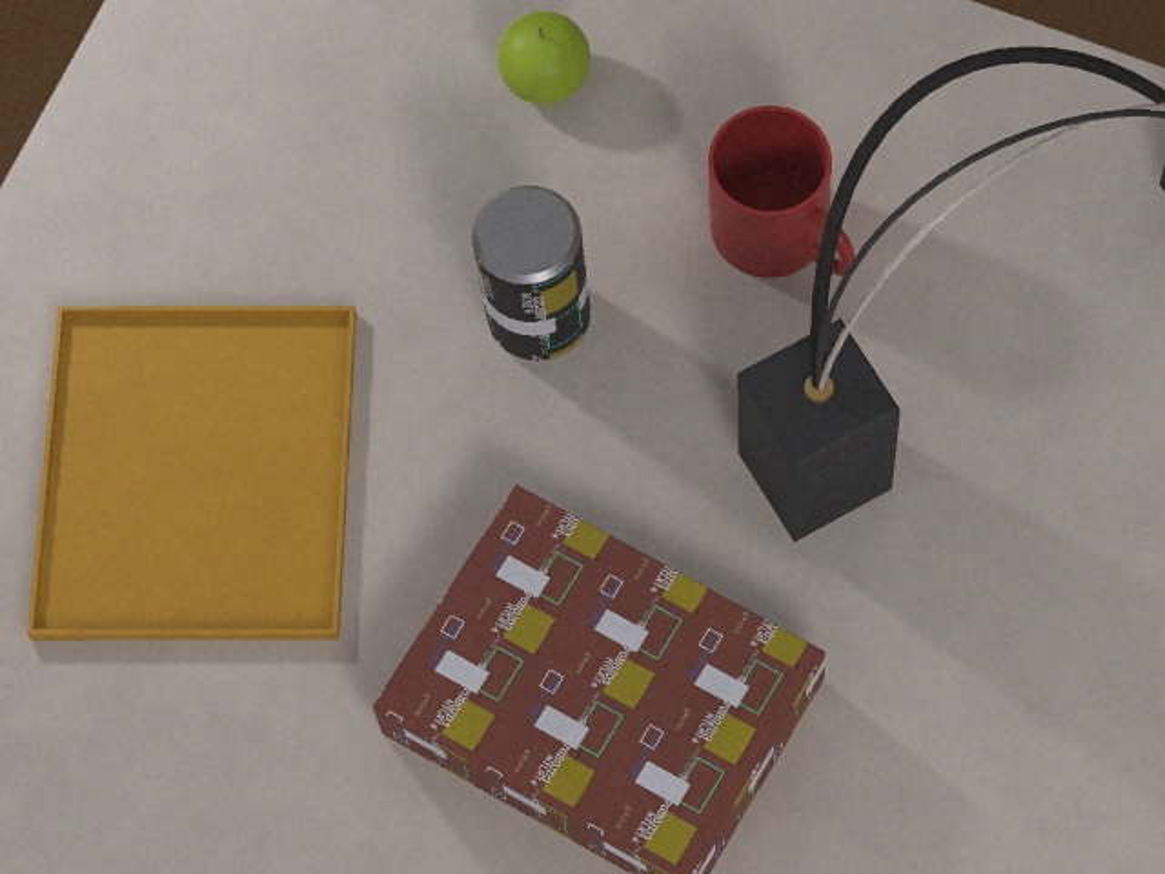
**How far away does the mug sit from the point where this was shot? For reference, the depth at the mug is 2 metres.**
2 metres.

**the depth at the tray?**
1.9 metres.

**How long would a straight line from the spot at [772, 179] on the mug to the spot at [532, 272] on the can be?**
0.2 metres.

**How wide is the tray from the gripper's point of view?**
0.2 metres.

